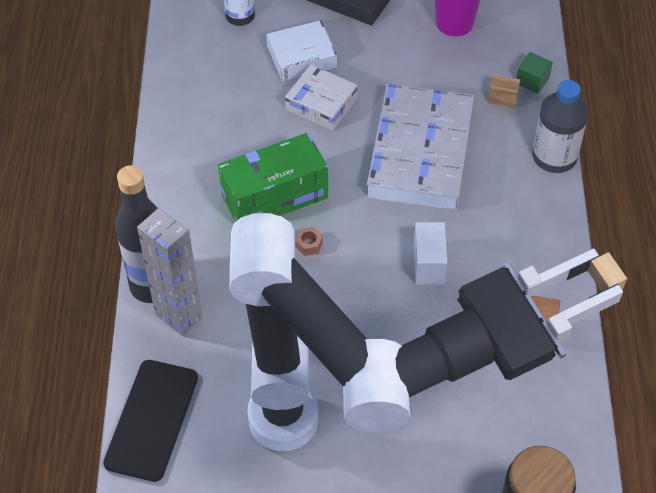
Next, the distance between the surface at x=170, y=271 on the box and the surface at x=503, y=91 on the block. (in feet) 1.9 ft
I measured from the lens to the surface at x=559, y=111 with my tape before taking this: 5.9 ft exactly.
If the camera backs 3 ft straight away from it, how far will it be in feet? 8.9 ft
